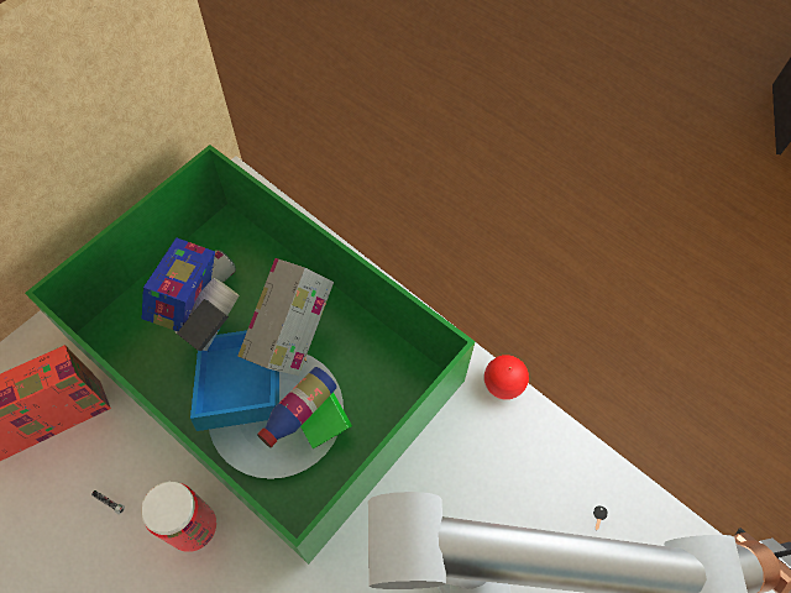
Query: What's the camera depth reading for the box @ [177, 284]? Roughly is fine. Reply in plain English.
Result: The depth of the box @ [177, 284] is 112 centimetres.
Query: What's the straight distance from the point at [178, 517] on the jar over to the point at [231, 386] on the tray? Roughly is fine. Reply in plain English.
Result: The straight-line distance between the point at [178, 517] on the jar and the point at [231, 386] on the tray is 26 centimetres.
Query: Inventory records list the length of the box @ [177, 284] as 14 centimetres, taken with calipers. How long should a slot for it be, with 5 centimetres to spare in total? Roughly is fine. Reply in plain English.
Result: Going by the figure you gave, it's 19 centimetres.
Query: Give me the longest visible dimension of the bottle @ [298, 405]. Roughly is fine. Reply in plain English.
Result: The true length of the bottle @ [298, 405], not its pixel size, is 13 centimetres.
